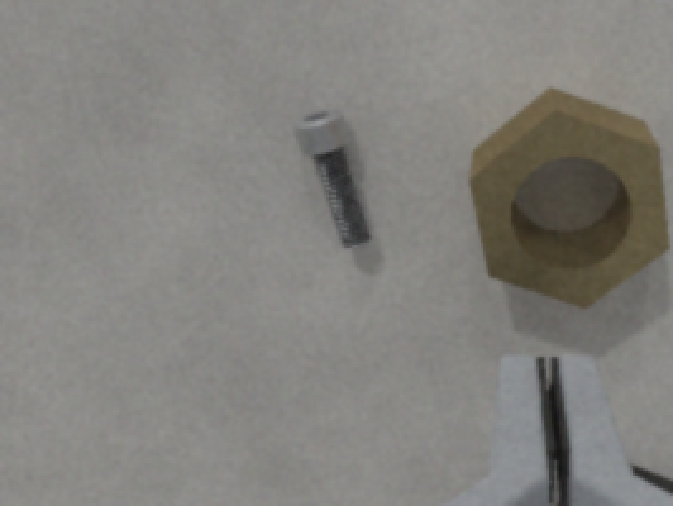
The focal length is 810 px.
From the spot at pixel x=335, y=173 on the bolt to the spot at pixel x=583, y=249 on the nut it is 5 cm.
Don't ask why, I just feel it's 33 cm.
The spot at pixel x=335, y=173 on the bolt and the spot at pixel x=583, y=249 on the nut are 5 cm apart.
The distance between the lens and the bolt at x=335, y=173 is 15 cm.
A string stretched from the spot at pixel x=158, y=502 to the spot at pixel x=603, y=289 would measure 12 cm.
